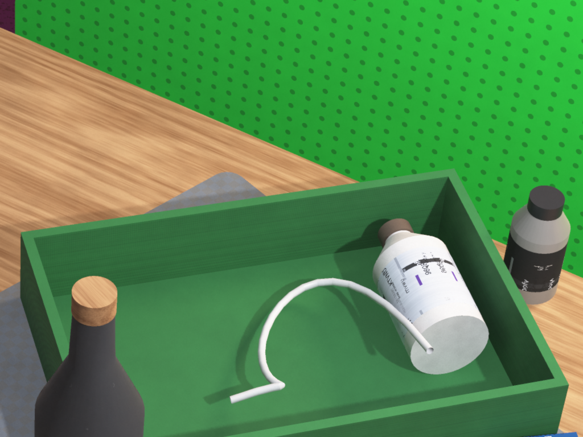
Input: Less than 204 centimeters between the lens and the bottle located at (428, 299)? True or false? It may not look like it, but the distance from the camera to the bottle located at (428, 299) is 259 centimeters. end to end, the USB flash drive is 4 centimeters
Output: False
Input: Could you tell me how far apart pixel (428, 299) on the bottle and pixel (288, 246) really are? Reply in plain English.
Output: 22 centimeters
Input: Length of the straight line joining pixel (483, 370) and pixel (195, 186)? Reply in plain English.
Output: It comes to 45 centimeters.
